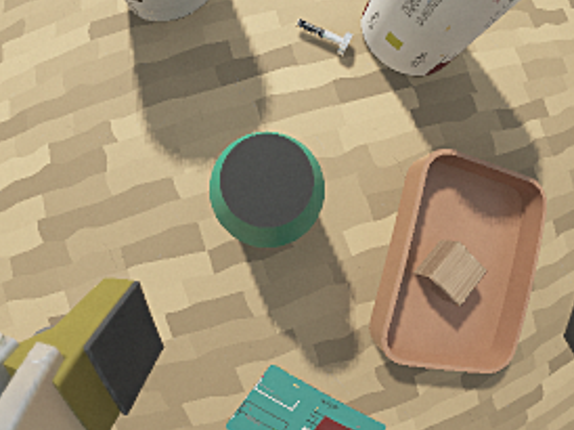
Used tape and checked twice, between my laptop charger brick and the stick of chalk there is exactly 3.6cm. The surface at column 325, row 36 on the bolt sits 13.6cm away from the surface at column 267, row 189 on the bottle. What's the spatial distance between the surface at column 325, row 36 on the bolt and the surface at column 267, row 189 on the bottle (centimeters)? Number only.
13.6
